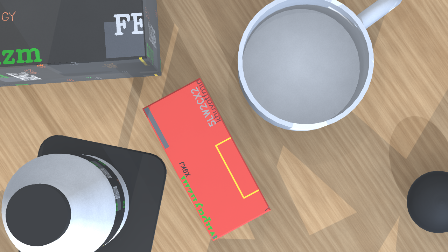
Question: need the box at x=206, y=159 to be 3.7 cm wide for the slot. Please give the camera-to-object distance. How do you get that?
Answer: True span ≈ 3.9 cm
Endpoints: (177, 174), (235, 144)
Span in pixels = √((235 - 177)² + (174 - 144)²) = 65 px
Focal length ≈ 1680 px
Distance = focal length · true span / span in pixels = 1680 · 3.9 / 65 = 100.8 cm
